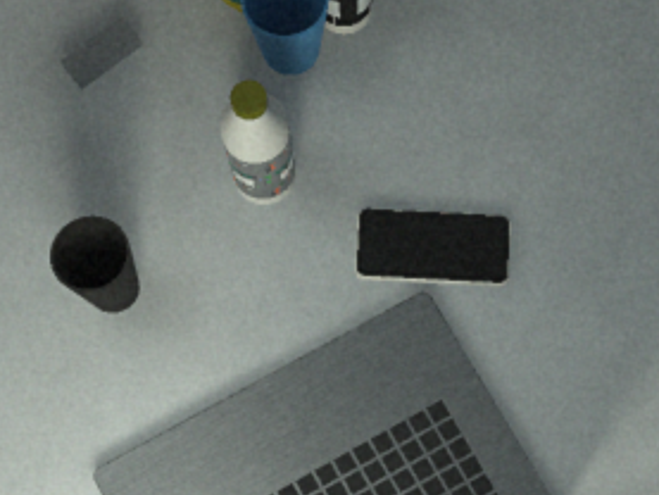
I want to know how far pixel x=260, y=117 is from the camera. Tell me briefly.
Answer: Close to 1024mm.
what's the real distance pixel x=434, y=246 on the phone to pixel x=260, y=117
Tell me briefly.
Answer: Roughly 219mm.
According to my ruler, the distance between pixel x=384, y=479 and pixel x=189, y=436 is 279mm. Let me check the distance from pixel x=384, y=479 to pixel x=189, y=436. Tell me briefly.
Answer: 279mm
